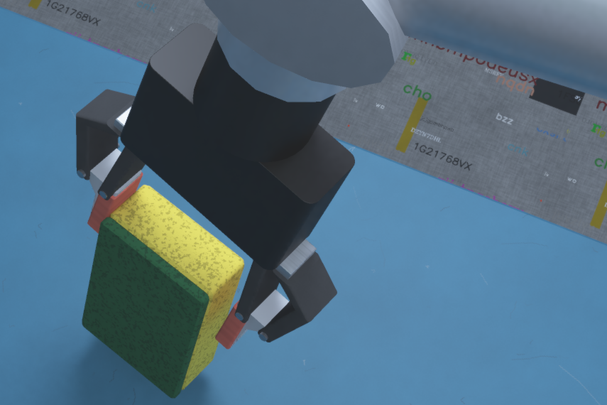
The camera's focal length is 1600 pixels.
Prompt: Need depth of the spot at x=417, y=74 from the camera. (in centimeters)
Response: 195 centimeters

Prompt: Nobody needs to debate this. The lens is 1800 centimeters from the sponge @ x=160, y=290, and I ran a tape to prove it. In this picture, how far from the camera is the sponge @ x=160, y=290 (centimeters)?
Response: I think there's been a mix-up: it looks like 79 centimeters, not 1800 centimeters.

